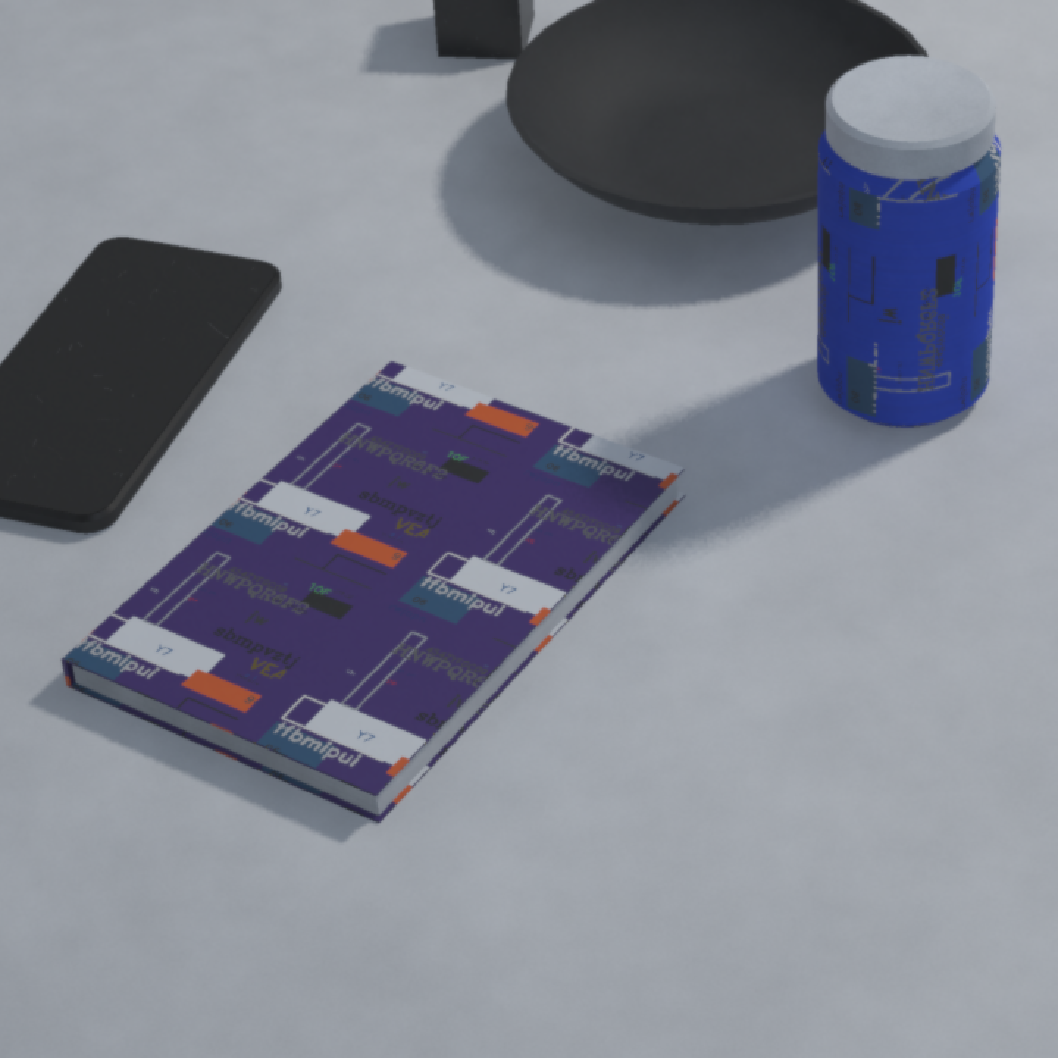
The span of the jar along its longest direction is 12.9cm.
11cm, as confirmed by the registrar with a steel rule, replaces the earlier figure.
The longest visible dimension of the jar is 11cm.
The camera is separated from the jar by 87.2cm.
